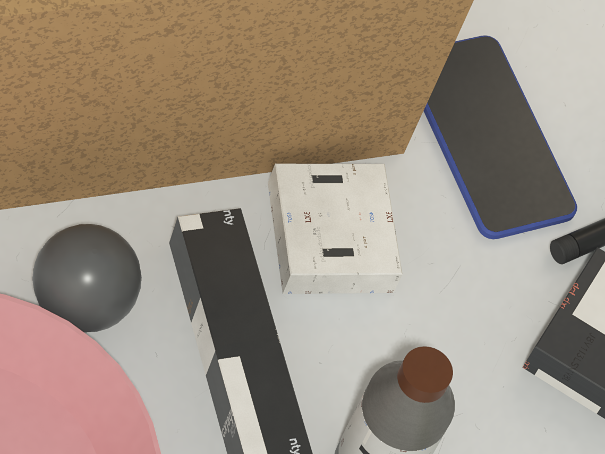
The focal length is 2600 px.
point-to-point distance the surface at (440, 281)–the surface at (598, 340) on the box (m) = 0.11
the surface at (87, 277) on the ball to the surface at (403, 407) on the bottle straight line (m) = 0.21
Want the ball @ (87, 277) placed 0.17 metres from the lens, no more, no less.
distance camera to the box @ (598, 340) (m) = 1.65
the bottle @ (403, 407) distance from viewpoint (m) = 1.51
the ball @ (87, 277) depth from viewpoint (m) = 1.56
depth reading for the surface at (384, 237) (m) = 1.66
